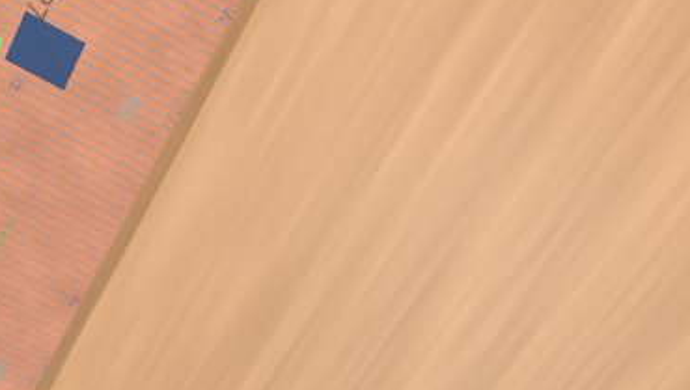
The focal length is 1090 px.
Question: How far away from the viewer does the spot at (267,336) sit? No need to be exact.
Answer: It's 0.15 m away.

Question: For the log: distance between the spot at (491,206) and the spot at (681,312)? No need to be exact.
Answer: Roughly 0.03 m.

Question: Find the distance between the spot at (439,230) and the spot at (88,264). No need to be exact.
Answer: ~1 m

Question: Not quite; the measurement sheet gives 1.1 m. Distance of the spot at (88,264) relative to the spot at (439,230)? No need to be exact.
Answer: That's given as 1.1 m.

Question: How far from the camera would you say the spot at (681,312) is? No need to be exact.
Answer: 0.16 m from the camera.

